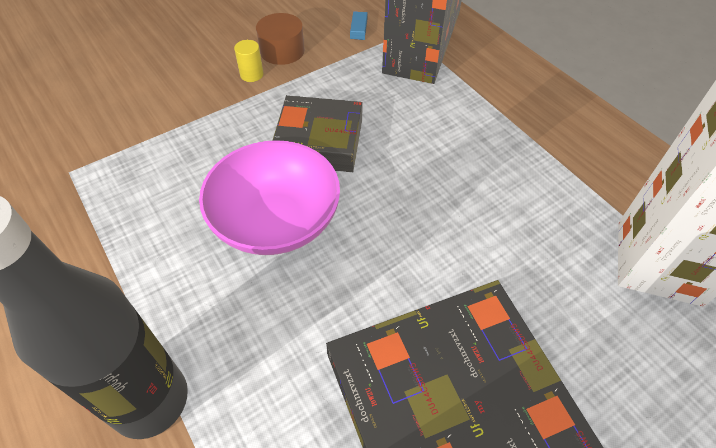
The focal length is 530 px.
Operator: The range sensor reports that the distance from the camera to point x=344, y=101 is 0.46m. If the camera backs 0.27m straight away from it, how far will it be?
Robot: 0.73m
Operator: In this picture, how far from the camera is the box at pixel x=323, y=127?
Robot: approx. 0.441m
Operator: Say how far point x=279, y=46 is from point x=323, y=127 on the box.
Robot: approx. 0.122m
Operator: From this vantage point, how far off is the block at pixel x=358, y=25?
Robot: approx. 0.548m
